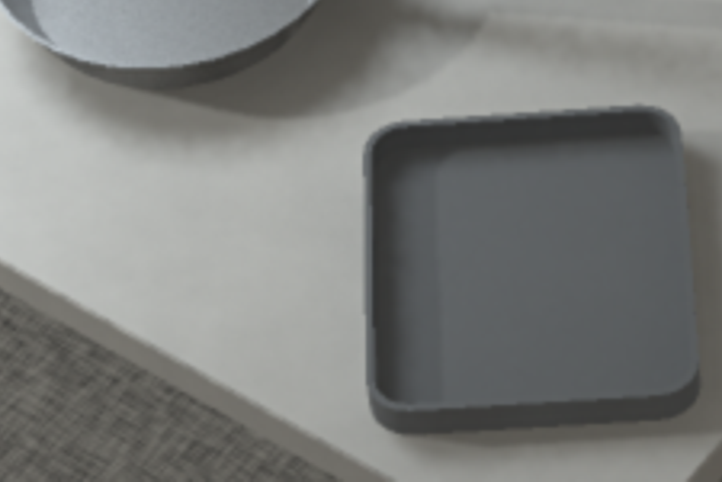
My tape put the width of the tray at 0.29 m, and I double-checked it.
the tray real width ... 0.29 m.
